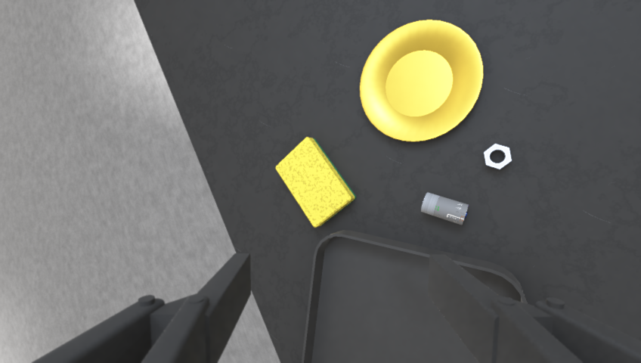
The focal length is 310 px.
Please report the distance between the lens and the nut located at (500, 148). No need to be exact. 36 cm.
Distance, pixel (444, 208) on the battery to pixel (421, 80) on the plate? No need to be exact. 17 cm.
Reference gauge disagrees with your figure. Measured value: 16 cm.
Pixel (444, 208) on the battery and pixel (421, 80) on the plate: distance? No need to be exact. 16 cm.
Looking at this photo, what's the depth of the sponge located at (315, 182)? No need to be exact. 44 cm.
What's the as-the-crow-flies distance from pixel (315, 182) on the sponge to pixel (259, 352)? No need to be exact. 141 cm.
